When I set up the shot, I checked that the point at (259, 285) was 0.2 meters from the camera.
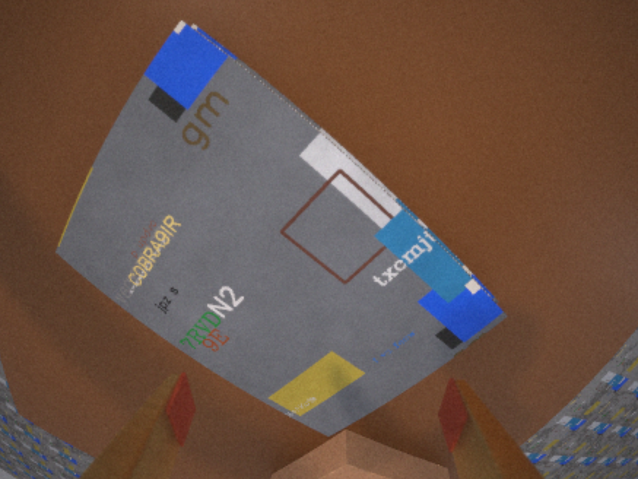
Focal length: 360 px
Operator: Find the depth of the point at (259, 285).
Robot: 0.2 meters
